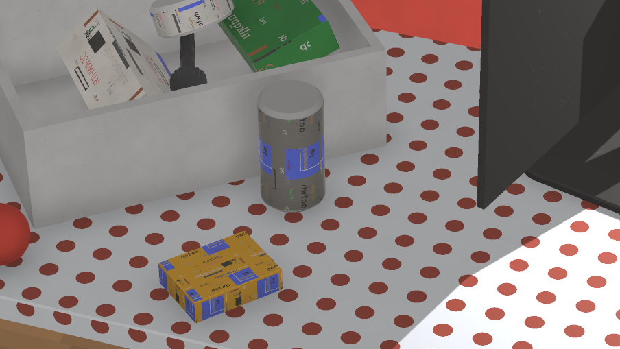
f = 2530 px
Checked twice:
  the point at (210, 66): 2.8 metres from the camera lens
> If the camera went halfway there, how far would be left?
1.4 metres.
